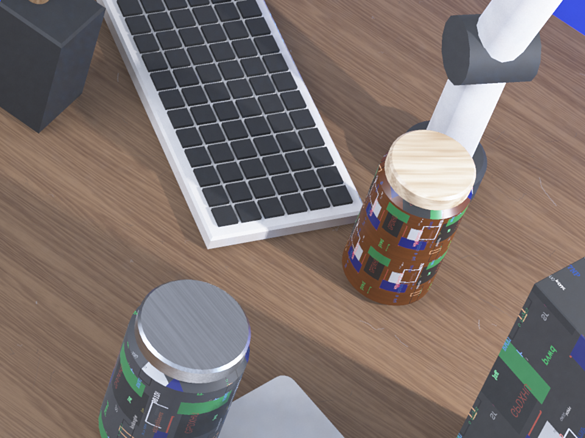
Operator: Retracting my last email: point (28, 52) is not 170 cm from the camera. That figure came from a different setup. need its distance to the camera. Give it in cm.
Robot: 215 cm.
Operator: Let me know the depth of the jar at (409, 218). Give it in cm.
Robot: 210 cm.
